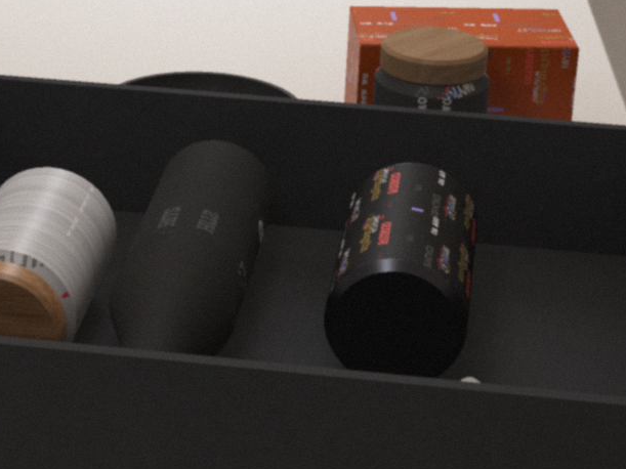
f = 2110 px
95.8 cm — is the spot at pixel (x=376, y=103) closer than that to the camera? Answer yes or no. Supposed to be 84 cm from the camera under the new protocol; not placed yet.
No

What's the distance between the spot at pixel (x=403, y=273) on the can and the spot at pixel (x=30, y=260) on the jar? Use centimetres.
16.9 cm

